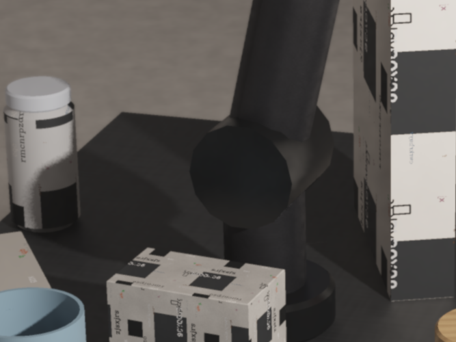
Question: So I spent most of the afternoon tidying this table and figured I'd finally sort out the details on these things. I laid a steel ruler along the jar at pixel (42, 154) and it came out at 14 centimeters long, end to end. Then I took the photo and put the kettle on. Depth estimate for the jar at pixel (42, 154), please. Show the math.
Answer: True size: about 14.0 cm (from the question)
Edges: (37, 76), (45, 232)
Size in the image = sqrt((45 - 37)^2 + (232 - 76)^2) = 156 px
Focal length: about 2140 px
Depth = focal length * true size / size in the image = 2140 * 14.0 / 156 = 192.1 cm
